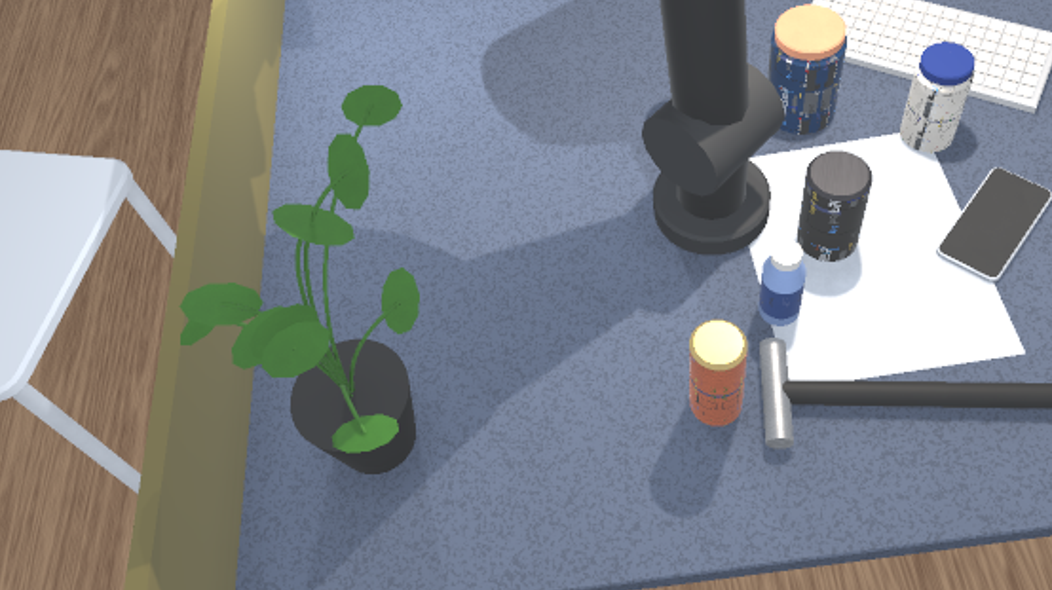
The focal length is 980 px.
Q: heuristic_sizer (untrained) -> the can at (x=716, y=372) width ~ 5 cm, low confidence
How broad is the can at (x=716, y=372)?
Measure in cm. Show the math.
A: Distance from the camera ≈ 91.4 cm
Endpoints: (690, 372), (743, 372)
Size in the image = 743 − 690 = 53 px
True size = distance from the camera × size in the image ÷ focal length = 91.4 × 53 ÷ 980 = 4.9 cm
